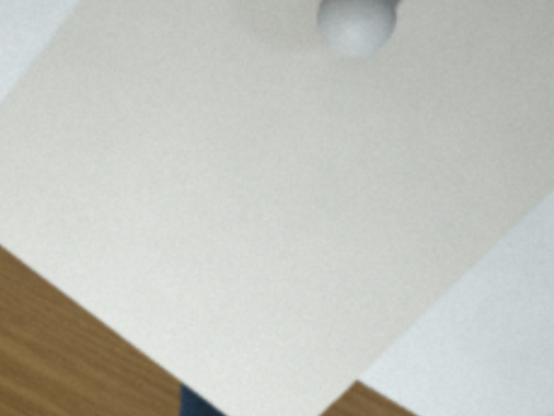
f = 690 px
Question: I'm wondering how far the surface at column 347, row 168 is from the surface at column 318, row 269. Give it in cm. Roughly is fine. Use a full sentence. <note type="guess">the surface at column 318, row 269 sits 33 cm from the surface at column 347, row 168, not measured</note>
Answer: As the crow flies, the surface at column 318, row 269 to the surface at column 347, row 168 is 7 cm.

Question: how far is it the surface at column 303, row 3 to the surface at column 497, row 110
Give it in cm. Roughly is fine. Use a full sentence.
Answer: Taking depth into account, the surface at column 303, row 3 and the surface at column 497, row 110 are 13 cm apart.

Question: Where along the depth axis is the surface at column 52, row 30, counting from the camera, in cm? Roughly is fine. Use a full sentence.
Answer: The surface at column 52, row 30 has a depth from the camera of 39 cm.

